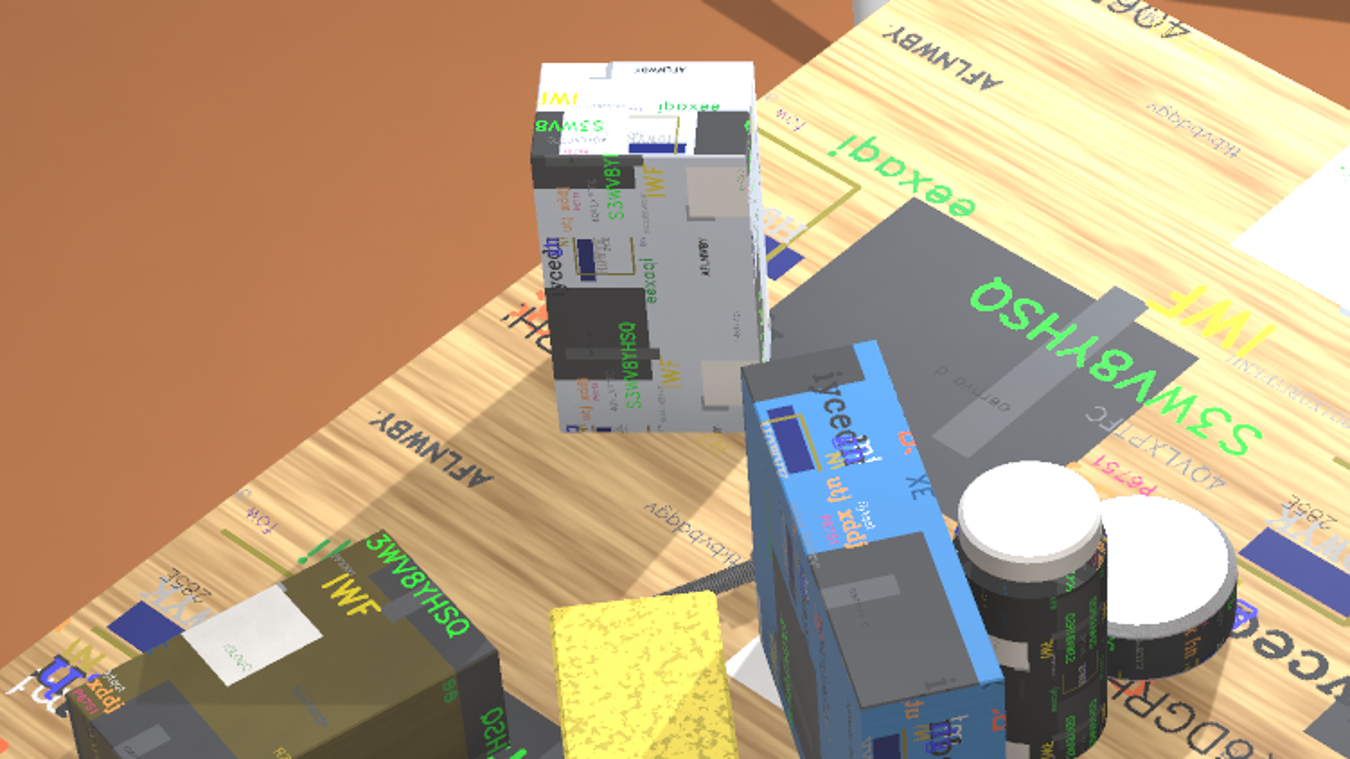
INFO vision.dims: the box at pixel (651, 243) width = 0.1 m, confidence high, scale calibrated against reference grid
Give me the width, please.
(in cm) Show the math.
Physical size = 10.0 cm (from the question)
Answer: 10.0 cm
